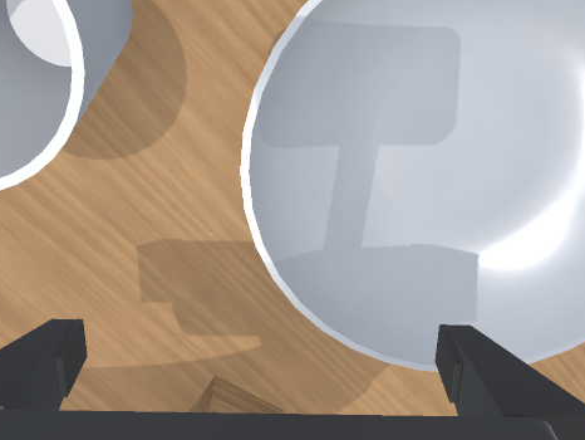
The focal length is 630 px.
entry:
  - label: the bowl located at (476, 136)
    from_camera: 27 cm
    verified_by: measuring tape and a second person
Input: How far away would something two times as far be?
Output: That comes to 54 cm.
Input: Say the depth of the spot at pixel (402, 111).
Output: The camera is 26.5 cm from the spot at pixel (402, 111).
